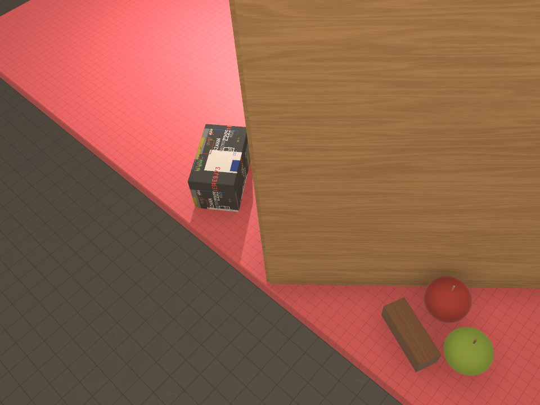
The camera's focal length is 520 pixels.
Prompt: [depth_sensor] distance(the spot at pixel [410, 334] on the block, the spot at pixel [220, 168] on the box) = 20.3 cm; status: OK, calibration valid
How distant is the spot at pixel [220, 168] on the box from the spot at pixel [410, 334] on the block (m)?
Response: 0.203 m

